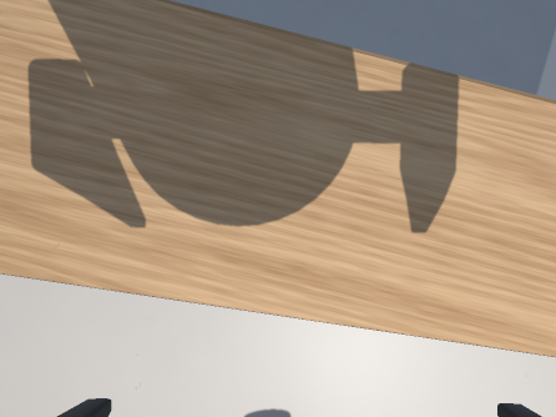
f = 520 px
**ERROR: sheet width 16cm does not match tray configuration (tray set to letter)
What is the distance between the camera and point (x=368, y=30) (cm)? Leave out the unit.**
107.4

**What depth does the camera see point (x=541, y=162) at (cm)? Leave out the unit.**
21.8

